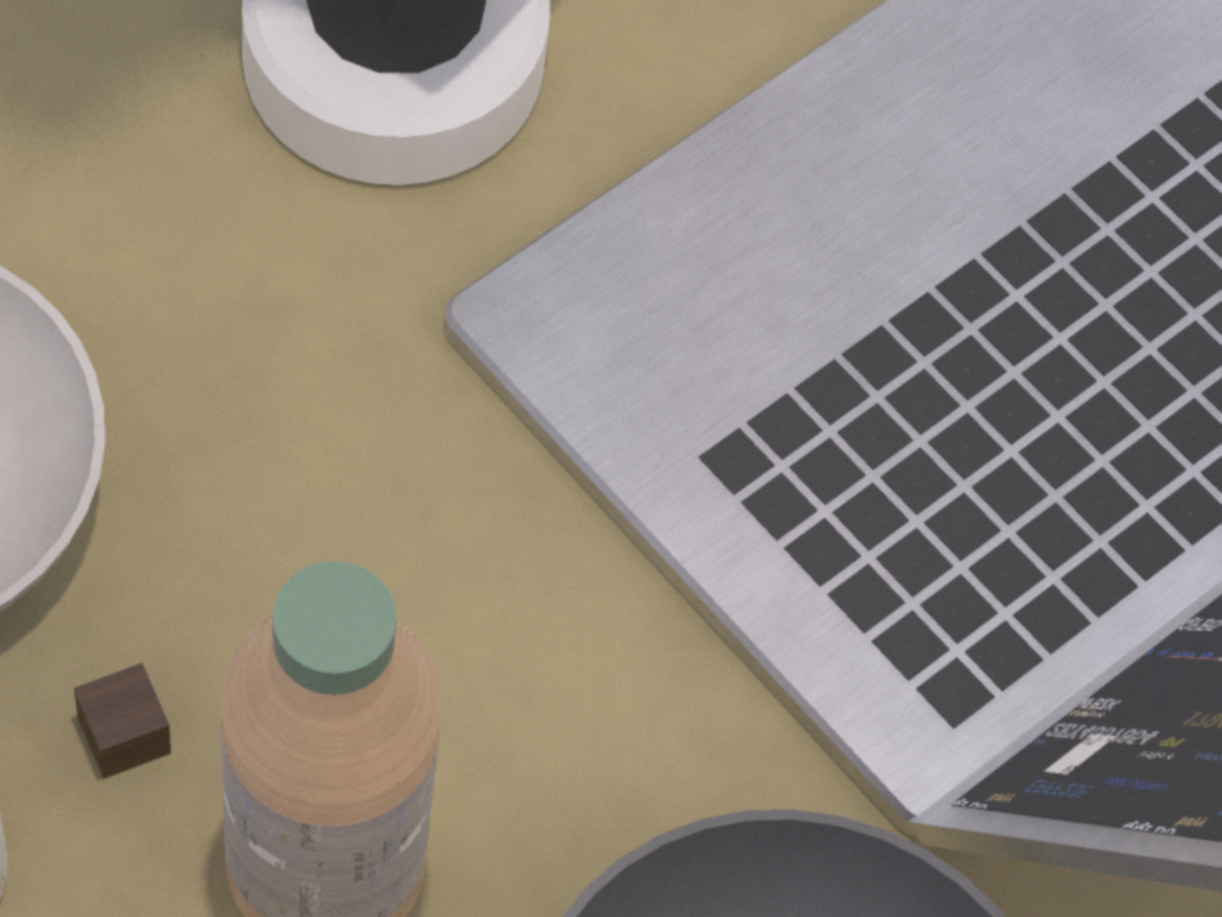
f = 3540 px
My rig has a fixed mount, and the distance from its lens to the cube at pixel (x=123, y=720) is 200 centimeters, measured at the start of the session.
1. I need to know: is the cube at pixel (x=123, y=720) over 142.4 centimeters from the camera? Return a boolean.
true
